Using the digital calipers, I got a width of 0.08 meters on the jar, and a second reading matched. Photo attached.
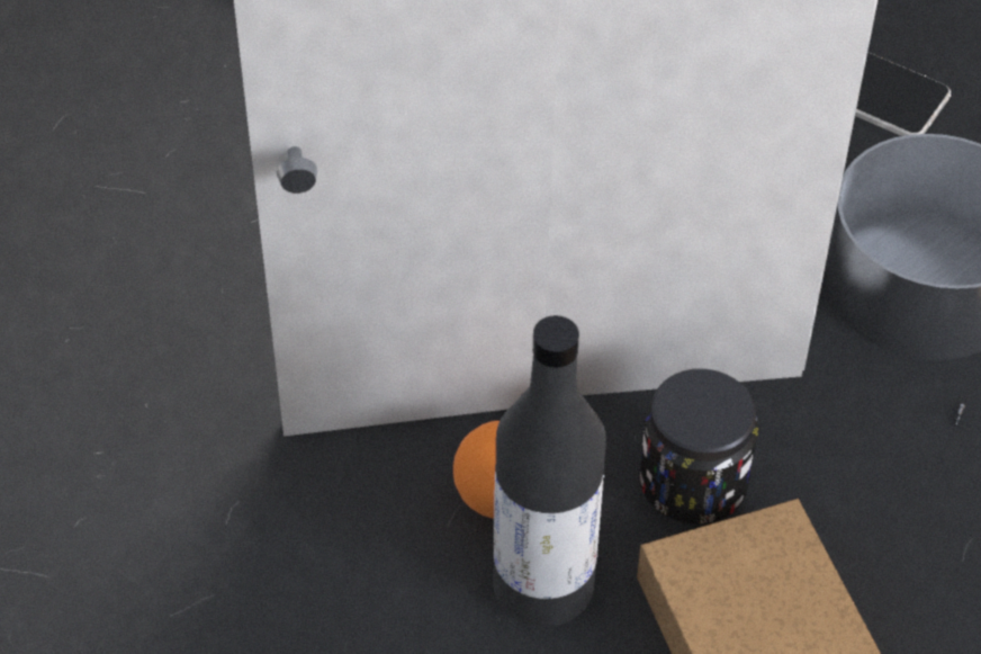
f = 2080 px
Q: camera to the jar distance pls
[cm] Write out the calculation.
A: Real size ≈ 8.0 cm (your figure)
Endpoints: (644, 438), (753, 454)
Apparent size = √((753 − 644)² + (454 − 438)²) = 110 px
Distance from the camera = focal length × real size / apparent size = 2080 × 8.0 / 110 = 151.3 cm
